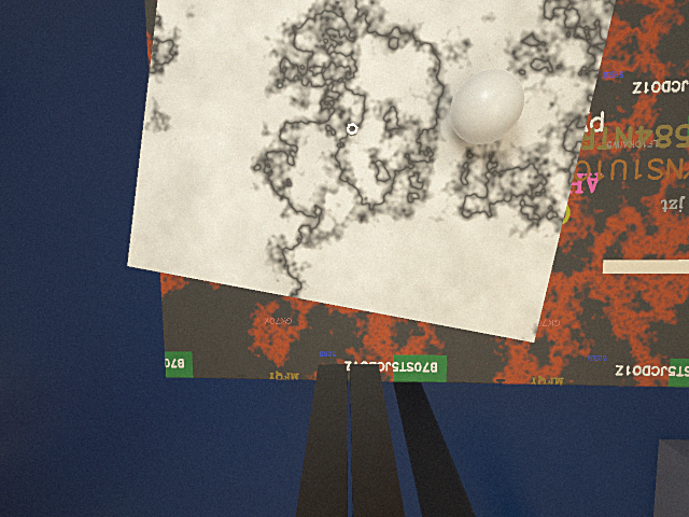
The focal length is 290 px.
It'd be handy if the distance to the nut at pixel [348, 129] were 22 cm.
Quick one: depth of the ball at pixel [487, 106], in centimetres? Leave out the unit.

22.4

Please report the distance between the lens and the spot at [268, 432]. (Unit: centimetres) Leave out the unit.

124.9

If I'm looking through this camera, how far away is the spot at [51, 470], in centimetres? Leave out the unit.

132.3

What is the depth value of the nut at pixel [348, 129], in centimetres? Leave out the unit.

27.9

